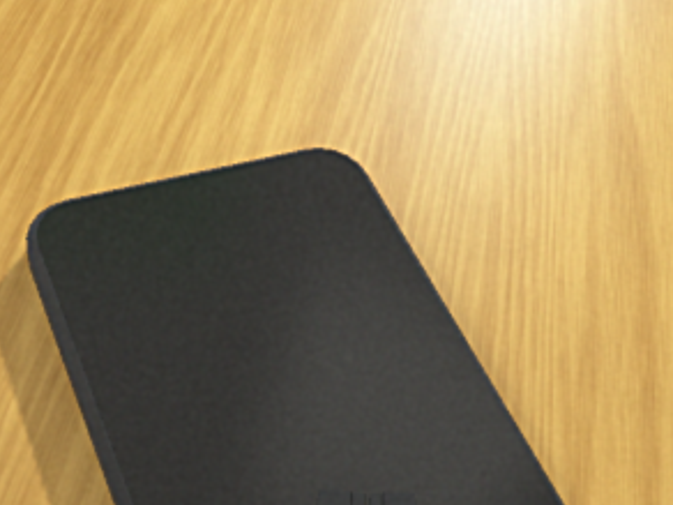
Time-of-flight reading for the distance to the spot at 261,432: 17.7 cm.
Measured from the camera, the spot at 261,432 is 17.7 cm away.
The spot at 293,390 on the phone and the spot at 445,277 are 5 cm apart.
